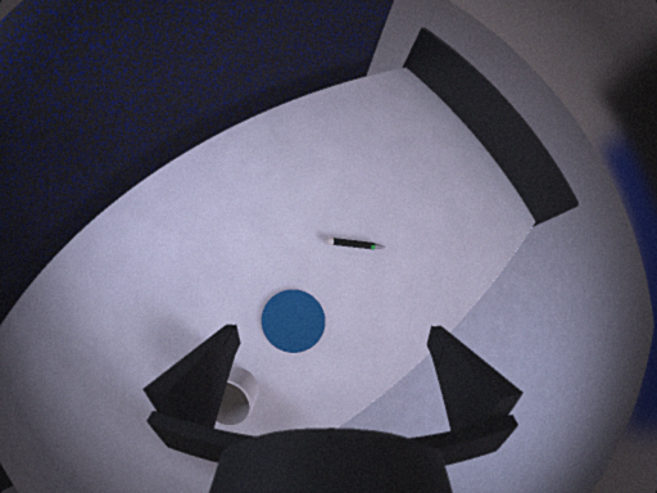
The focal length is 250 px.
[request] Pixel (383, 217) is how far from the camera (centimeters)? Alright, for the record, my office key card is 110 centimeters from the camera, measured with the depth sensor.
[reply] 43.8 centimeters.
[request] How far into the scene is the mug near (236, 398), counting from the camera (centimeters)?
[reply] 32.1 centimeters.
